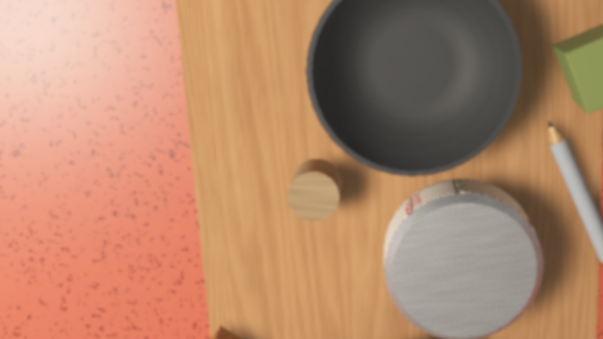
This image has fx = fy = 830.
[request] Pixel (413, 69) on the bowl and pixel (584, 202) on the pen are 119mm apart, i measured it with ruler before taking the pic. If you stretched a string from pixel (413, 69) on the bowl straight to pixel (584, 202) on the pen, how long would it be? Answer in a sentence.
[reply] The 3D distance between pixel (413, 69) on the bowl and pixel (584, 202) on the pen comes to 119mm.
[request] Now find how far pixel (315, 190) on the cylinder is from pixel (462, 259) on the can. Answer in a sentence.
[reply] Between pixel (462, 259) on the can and pixel (315, 190) on the cylinder, the distance is 86mm.
